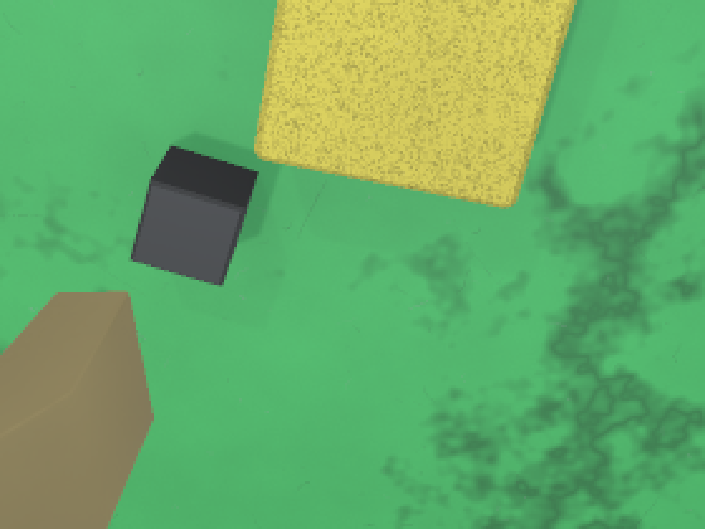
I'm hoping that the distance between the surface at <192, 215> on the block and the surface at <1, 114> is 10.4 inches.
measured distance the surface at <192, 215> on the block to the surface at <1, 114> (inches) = 2.7
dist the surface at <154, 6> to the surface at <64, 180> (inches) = 2.5
